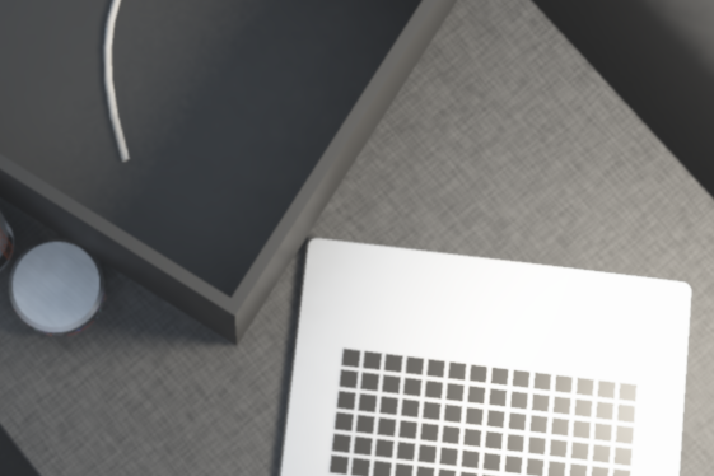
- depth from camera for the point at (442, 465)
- 5 feet, roughly.
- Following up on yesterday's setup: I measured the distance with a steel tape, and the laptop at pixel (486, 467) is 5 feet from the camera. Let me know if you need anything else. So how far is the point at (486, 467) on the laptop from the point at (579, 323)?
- 0.5 feet
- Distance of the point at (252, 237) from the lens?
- Depth: 5.1 feet.
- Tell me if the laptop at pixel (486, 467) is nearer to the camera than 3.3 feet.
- no
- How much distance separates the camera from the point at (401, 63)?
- Depth: 4.8 feet.
